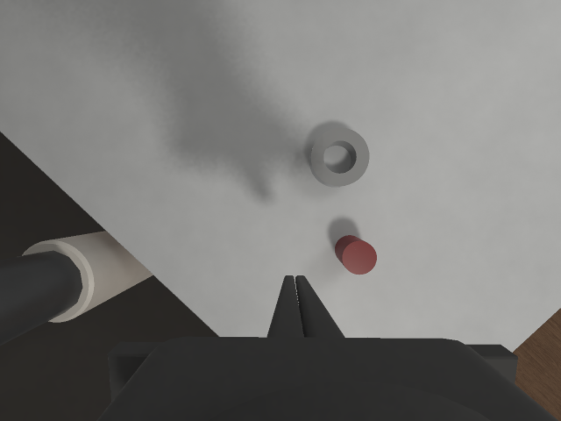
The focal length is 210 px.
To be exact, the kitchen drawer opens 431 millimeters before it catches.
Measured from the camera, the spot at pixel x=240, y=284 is 240 millimeters away.
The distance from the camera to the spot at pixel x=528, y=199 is 223 millimeters.
